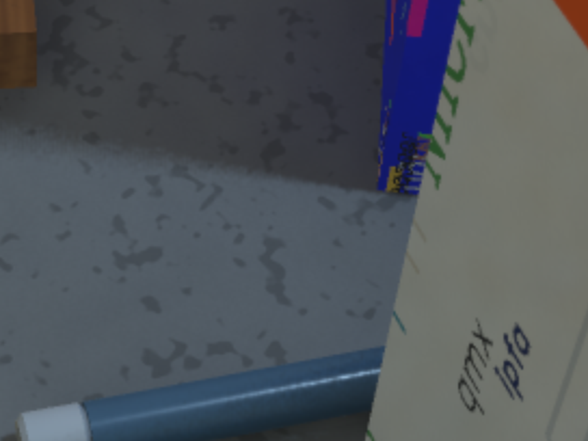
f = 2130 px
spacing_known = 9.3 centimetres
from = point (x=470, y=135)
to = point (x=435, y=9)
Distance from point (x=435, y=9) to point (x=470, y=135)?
9.3 centimetres
